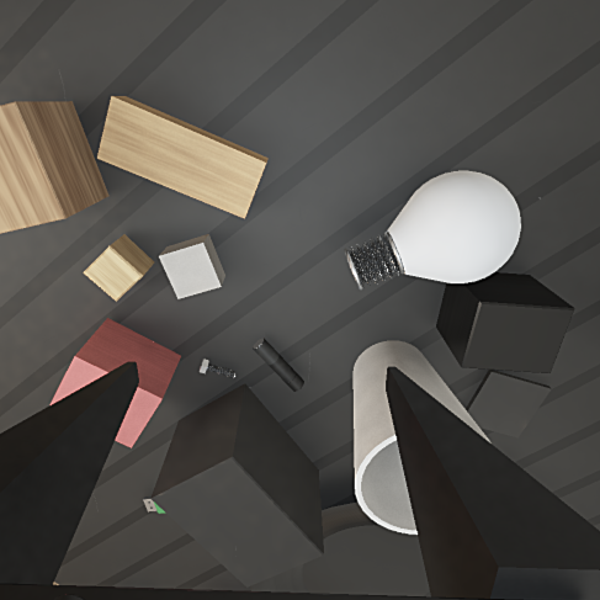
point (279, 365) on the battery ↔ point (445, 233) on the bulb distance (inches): 5.5
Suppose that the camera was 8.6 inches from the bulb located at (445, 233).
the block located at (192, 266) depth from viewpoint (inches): 10.5
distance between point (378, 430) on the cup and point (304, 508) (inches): 4.6
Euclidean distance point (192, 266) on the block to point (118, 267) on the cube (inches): 1.7
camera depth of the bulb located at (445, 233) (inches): 8.6
